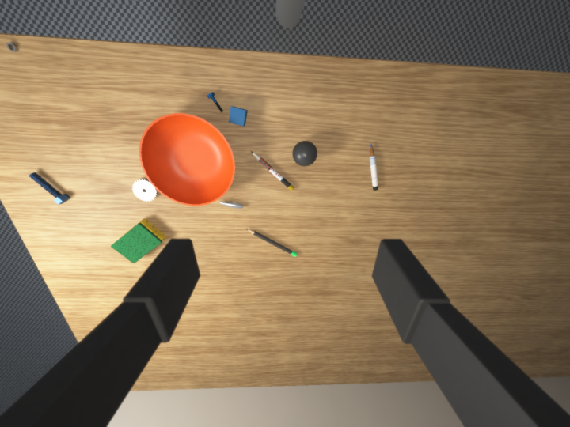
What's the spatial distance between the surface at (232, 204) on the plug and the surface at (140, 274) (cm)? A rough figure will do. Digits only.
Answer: 28
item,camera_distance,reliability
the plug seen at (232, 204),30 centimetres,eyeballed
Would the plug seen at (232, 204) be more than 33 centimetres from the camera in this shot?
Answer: Yes
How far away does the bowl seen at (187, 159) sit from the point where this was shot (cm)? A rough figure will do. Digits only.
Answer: 39
